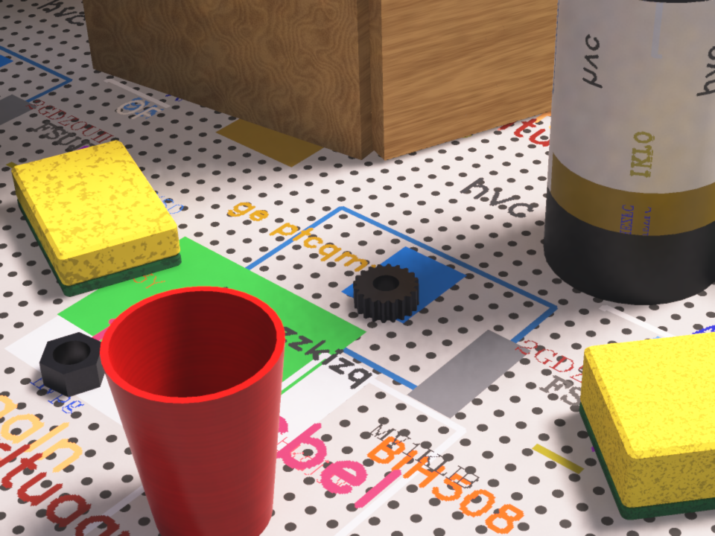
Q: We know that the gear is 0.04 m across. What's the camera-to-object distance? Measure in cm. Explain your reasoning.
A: Physical size ≈ 4.0 cm, as given
Opposite edges: (354, 293), (418, 293)
Apparent size = 418 - 354 = 64 px
Focal length ≈ 1420 px
Depth = focal length · physical size / apparent size = 1420 · 4.0 / 64 = 88.8 cm
